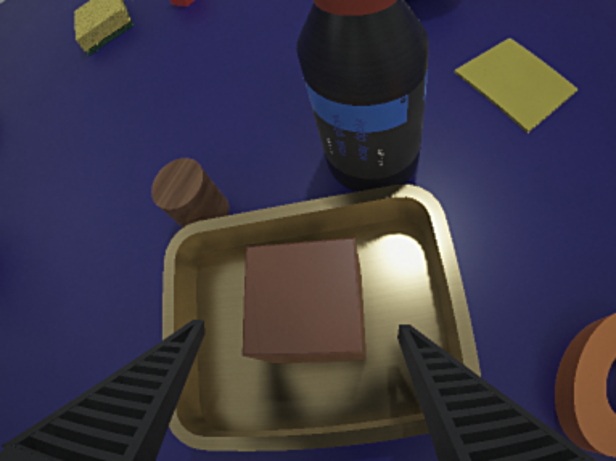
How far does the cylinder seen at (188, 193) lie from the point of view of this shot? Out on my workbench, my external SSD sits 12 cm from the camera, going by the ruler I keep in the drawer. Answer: Approx. 16.6 cm
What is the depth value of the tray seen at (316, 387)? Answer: Approx. 15.1 cm
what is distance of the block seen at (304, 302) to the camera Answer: Approx. 12.6 cm
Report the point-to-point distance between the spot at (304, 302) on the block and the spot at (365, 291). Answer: Approx. 4.7 cm
